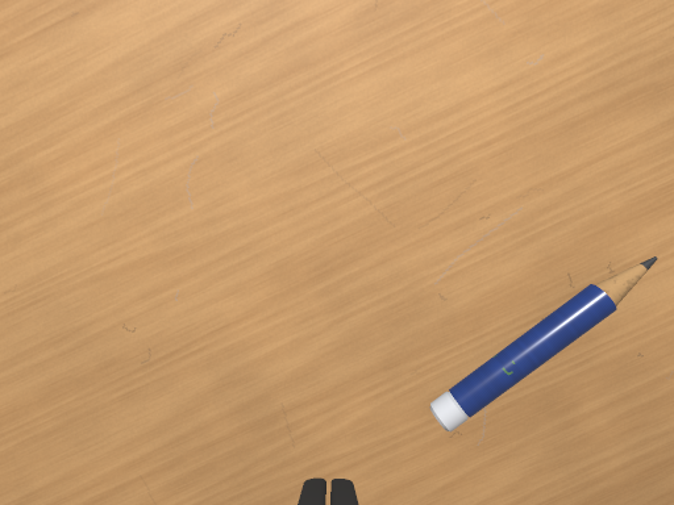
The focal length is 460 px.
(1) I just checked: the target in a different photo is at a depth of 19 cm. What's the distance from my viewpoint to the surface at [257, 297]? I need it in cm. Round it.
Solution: 15 cm
